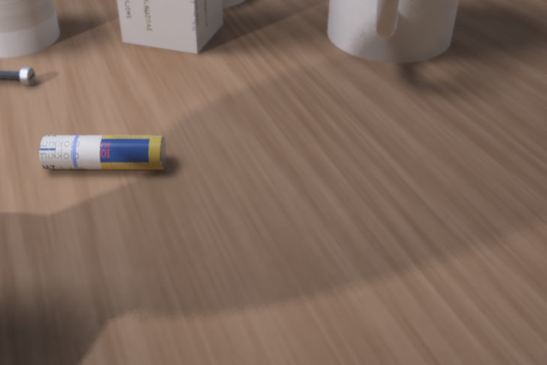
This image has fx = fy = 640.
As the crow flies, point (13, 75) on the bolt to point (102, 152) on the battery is 9.5 cm.
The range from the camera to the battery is 26 cm.
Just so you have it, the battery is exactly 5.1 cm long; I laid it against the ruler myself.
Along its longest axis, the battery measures 5.1 cm.
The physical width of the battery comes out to 1.4 cm.
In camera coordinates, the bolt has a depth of 32.2 cm.
